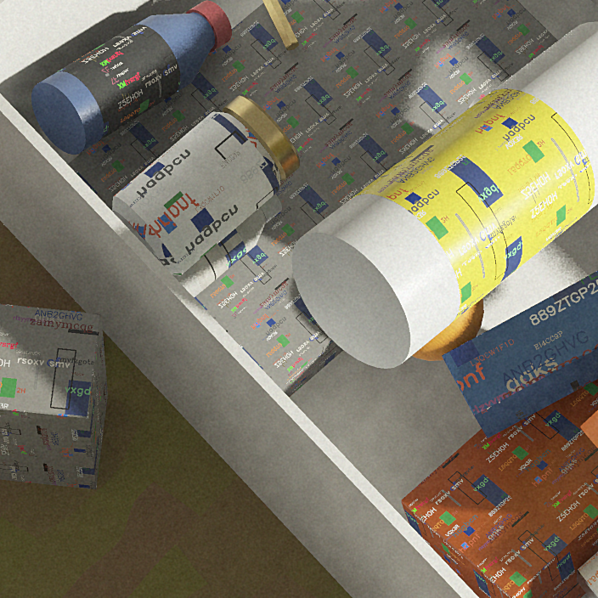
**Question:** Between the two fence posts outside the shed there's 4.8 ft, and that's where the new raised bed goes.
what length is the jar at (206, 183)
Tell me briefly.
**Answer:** Around 0.3 ft, longest side.

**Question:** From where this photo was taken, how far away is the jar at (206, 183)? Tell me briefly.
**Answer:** Somewhere near 5.2 ft.

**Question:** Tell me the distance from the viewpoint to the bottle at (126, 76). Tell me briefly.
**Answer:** Around 5.4 ft.

